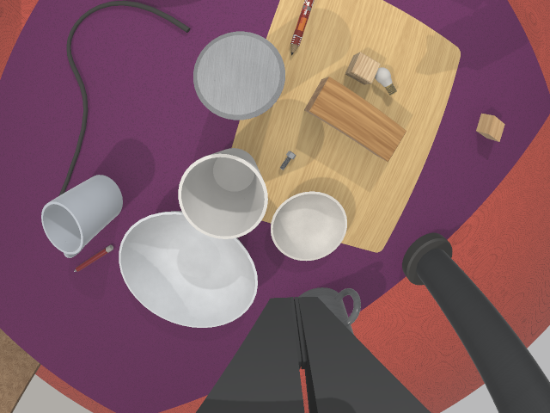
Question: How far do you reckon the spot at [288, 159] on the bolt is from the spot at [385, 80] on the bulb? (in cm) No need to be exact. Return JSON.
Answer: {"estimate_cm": 15}

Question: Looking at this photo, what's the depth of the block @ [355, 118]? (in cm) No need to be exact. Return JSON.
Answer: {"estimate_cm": 26}

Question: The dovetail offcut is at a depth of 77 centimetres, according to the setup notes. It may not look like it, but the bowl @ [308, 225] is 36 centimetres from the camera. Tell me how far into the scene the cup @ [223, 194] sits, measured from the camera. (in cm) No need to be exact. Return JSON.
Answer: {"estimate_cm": 32}

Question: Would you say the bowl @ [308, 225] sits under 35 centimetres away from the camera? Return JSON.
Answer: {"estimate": false}

